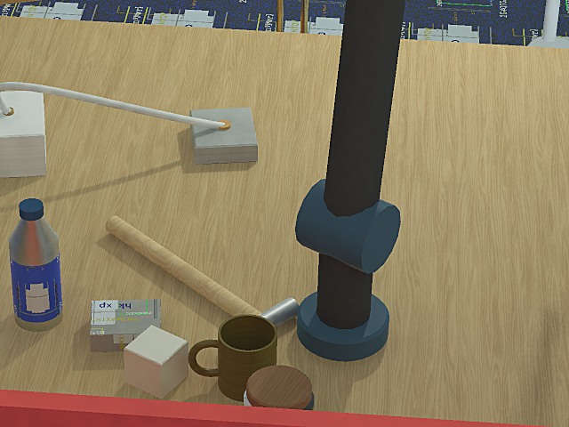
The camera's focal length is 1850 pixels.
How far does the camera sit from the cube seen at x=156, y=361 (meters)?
2.23m.

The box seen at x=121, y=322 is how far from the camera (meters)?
2.33m.

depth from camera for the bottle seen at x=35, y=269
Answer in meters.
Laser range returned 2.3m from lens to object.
2.3m.

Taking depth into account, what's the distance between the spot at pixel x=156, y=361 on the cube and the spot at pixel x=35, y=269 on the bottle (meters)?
0.2m.

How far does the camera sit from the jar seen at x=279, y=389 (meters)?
2.12m.

